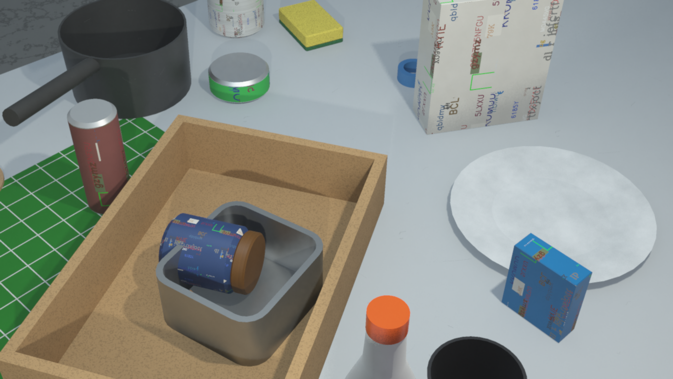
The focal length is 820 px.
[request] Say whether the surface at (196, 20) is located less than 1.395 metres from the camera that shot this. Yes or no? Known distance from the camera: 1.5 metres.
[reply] No
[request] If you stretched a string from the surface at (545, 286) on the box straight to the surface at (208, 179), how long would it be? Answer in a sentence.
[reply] Measured in 3D, the distance from the surface at (545, 286) on the box to the surface at (208, 179) is 0.493 metres.
